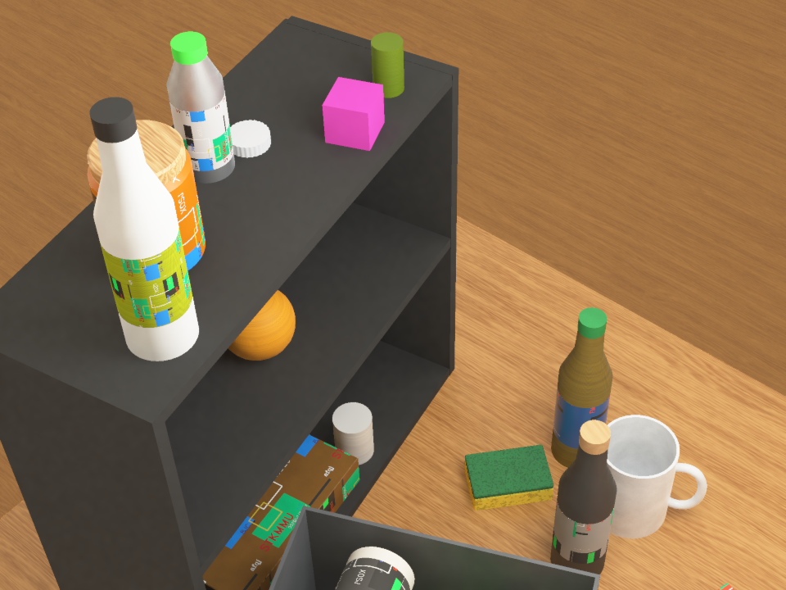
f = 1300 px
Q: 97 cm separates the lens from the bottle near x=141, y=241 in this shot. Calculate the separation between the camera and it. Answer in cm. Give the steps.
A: Distance ≈ 97.0 cm (as stated)
There's nothing to calculate: the depth is 97.0 cm.
